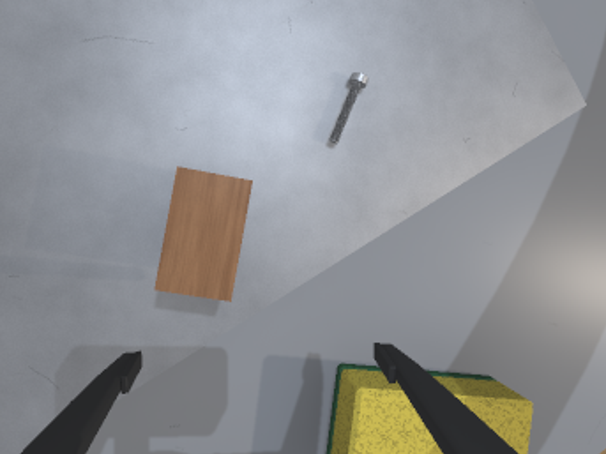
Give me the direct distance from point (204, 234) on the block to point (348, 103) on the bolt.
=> 10.4 centimetres.
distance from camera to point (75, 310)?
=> 17.7 centimetres.
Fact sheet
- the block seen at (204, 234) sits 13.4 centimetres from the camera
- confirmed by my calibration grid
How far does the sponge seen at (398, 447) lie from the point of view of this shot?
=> 17.5 centimetres.
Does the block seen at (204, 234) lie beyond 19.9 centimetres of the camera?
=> No.
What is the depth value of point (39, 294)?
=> 15.9 centimetres.
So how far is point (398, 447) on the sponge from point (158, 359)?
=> 11.2 centimetres.
